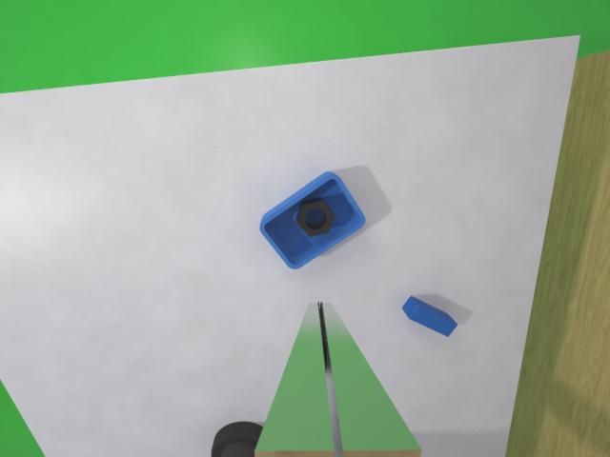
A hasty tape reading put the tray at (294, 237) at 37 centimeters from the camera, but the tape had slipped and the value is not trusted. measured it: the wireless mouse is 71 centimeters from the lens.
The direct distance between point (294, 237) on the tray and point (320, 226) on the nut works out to 4 centimeters.
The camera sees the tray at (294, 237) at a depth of 33 centimeters.
